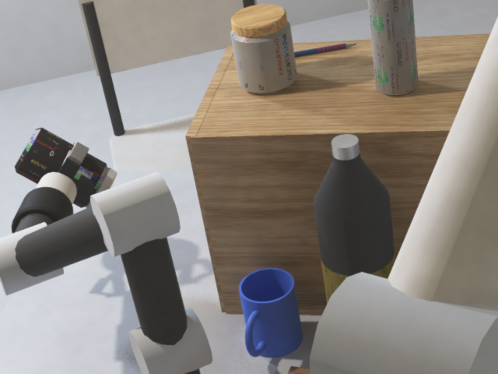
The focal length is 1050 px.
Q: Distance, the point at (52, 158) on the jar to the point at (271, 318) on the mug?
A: I get 0.38 meters.
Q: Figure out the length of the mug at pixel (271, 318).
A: Around 0.11 meters, longest side.
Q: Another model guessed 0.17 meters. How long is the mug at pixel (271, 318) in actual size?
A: Roughly 0.11 meters at its longest.
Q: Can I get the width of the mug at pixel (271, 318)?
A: Probably around 0.07 meters.
